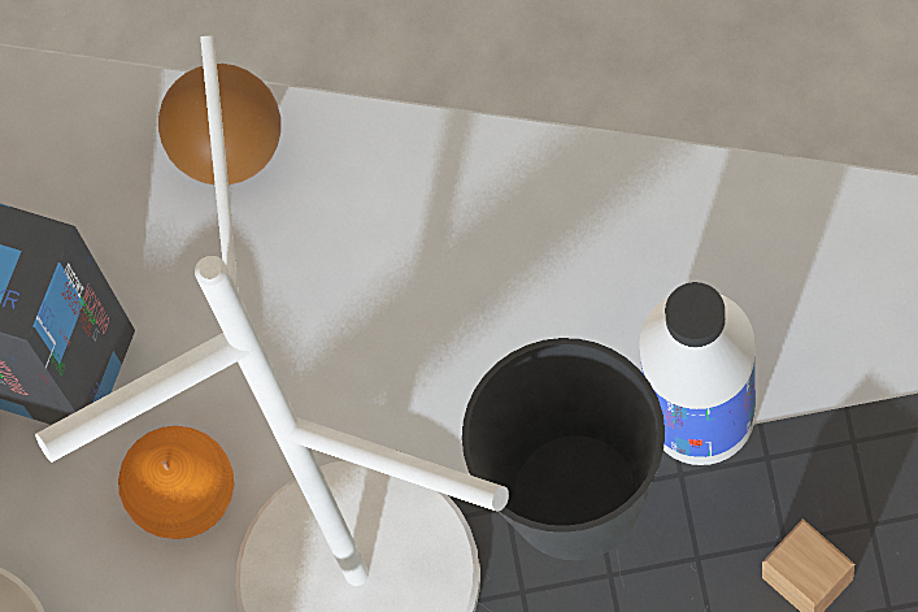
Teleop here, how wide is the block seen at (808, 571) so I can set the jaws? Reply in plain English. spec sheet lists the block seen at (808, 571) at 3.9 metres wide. About 0.04 metres, going by the photo. Is 3.9 metres a typo?
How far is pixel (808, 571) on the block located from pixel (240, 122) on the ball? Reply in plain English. ~0.39 metres
